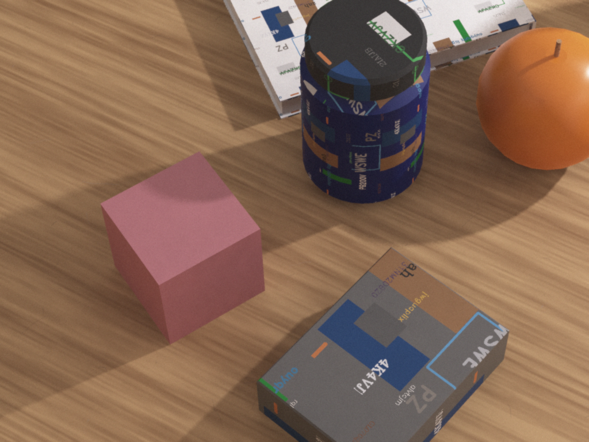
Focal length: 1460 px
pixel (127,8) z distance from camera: 794 millimetres
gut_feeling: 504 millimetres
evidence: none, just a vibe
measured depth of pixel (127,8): 794 millimetres
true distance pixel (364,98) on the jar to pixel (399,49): 27 millimetres
